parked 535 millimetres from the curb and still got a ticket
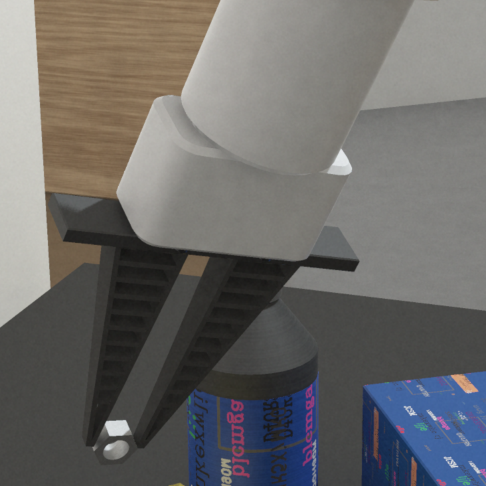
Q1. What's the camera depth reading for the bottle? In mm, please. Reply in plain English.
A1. Measured from the camera, the bottle is 750 millimetres away.

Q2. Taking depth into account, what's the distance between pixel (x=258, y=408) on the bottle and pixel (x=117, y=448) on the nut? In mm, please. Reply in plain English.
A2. As the crow flies, pixel (x=258, y=408) on the bottle to pixel (x=117, y=448) on the nut is 139 millimetres.

